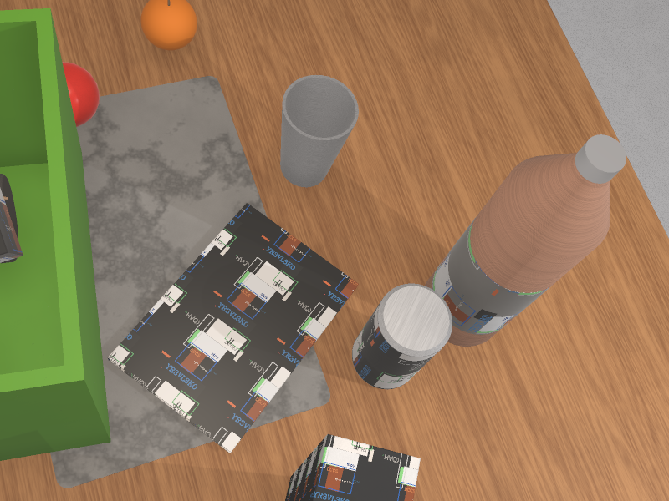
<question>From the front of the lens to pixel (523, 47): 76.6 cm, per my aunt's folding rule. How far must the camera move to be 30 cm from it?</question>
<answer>46.6 cm</answer>
